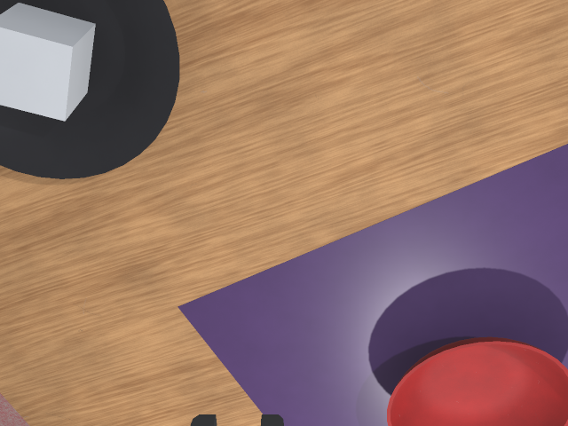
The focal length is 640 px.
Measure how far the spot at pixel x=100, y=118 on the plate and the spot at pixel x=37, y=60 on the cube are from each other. It's about 2.7 inches.
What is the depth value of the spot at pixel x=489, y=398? The camera is 21.3 inches from the spot at pixel x=489, y=398.
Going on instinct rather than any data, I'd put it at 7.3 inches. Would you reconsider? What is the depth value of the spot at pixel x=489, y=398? Around 21.3 inches.
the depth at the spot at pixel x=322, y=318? That's 19.9 inches.
